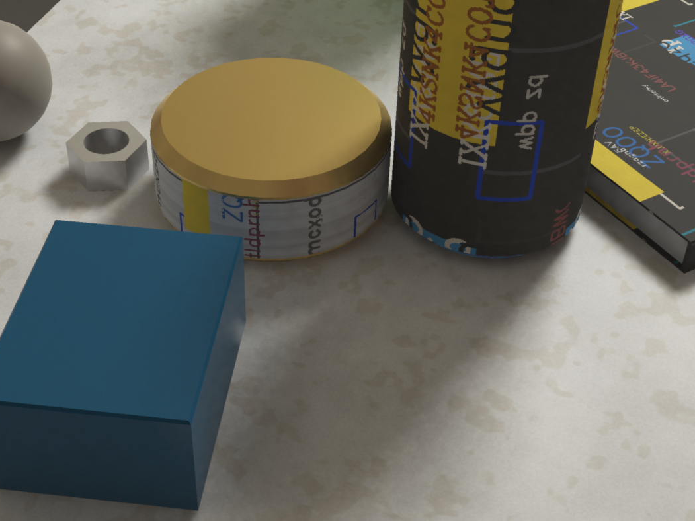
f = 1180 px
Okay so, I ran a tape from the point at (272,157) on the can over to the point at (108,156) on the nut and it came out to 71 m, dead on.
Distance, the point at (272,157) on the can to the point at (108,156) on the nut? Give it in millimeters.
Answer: Roughly 71 millimeters. The 71 m figure must have the wrong number or unit.
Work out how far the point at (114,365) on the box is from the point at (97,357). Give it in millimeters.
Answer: Around 6 millimeters
